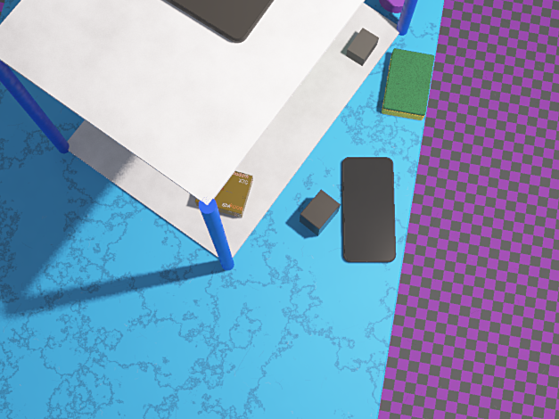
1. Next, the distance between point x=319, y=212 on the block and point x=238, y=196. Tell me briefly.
Roughly 11 cm.
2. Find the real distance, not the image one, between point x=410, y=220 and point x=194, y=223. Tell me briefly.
roughly 85.9 cm
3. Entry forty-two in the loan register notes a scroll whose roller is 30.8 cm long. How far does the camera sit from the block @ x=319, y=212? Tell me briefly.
108.3 cm or so.
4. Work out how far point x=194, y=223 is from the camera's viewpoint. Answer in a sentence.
That's 111.9 cm.
